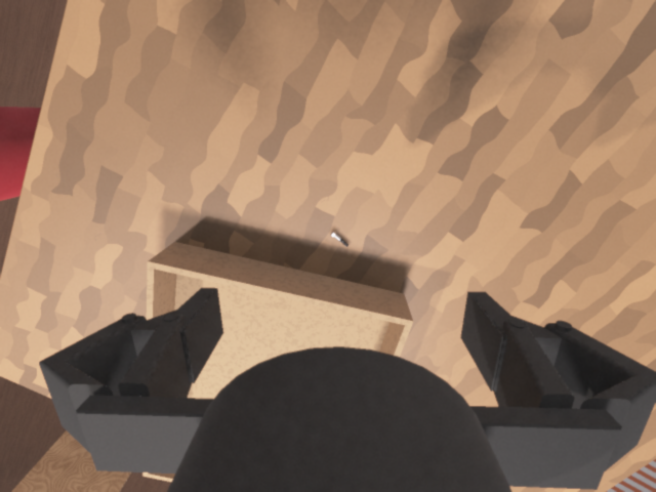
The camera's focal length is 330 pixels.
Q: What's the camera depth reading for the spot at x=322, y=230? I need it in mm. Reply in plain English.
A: Approximately 257 millimeters.
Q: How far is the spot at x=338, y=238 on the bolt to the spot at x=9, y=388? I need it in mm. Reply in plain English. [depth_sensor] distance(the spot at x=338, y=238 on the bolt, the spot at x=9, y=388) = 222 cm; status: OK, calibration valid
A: You said it's 2220 millimeters.
